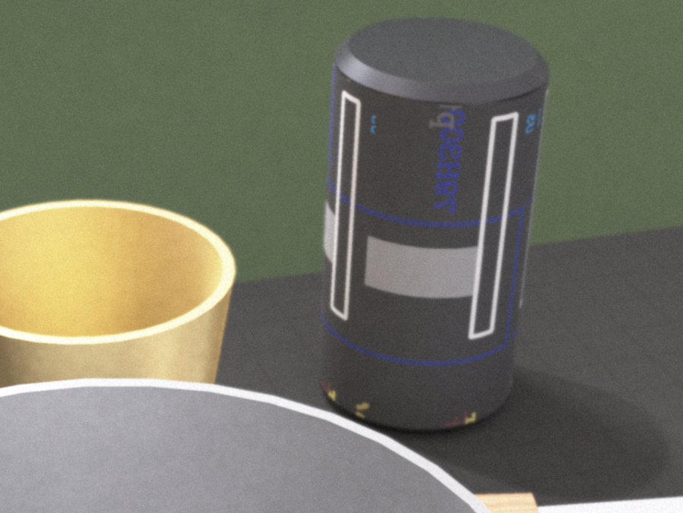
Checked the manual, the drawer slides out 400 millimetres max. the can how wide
about 64 millimetres
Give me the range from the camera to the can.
about 487 millimetres
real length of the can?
about 133 millimetres
